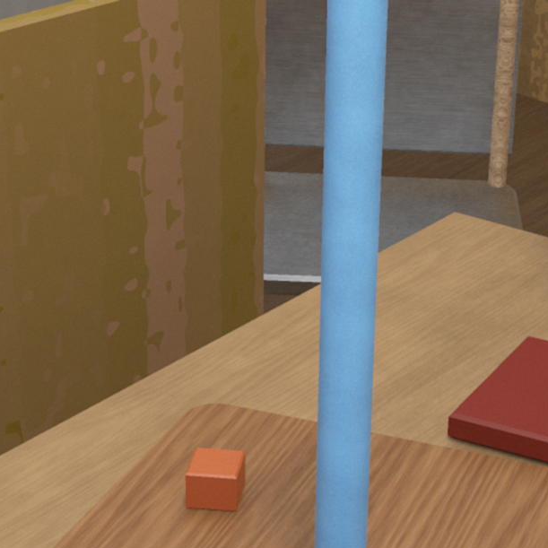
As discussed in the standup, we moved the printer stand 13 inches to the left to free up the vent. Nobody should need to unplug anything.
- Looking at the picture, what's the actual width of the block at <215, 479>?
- 1.1 inches
